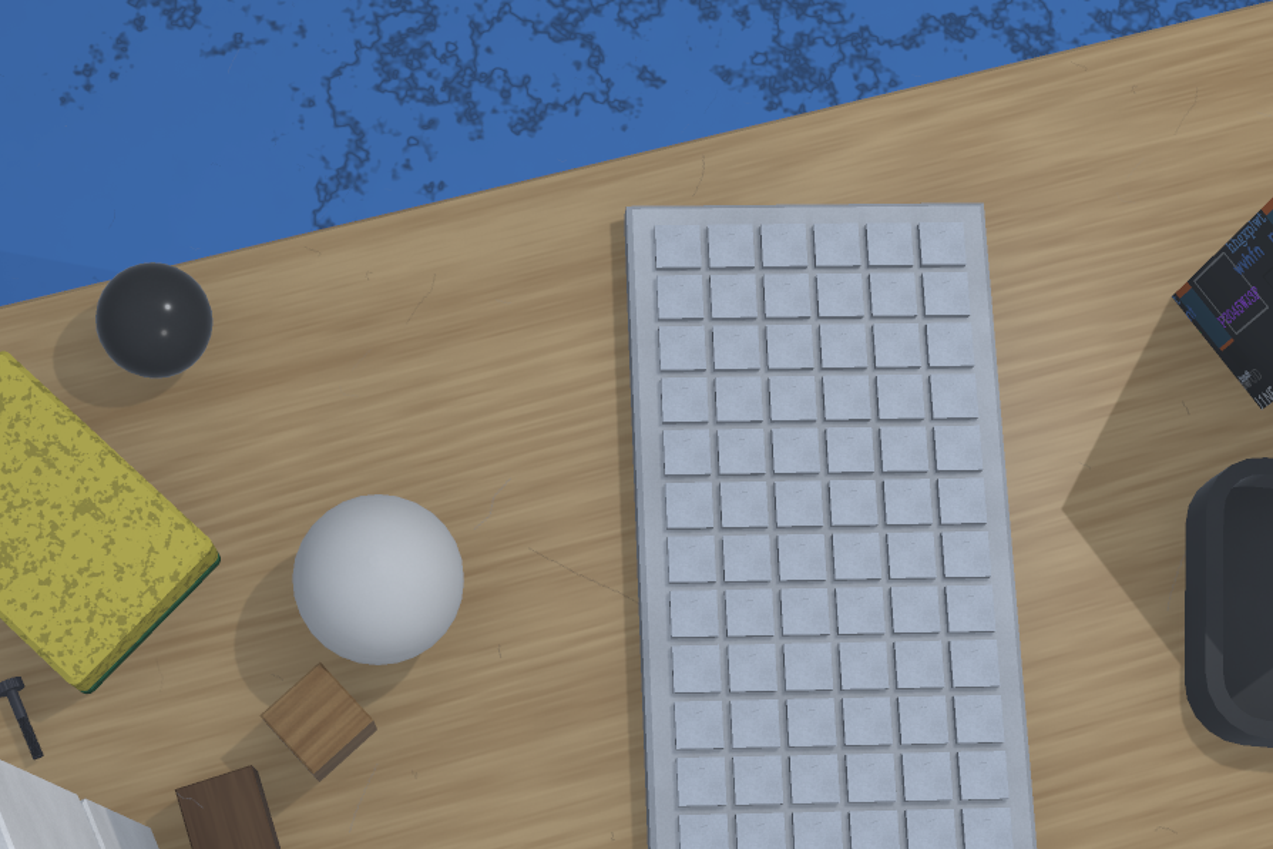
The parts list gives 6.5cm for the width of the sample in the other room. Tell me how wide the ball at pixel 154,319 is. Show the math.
Distance: about 63.2 cm
Opposite edges: (112, 278), (195, 361)
Size in the image = sqrt((195 - 112)^2 + (361 - 278)^2) = 117 px
Focal length: about 1860 px
Physical size = distance * size in the image / focal length = 63.2 * 117 / 1860 = 4.0 cm
